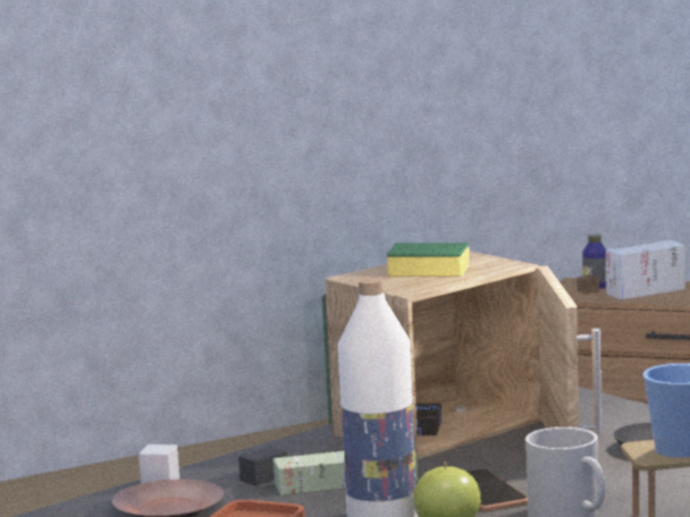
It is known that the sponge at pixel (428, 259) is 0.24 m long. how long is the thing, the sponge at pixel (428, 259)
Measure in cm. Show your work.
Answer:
Actual size = 24.0 cm (your figure)
No estimate is needed, so the answer is 24.0 cm.
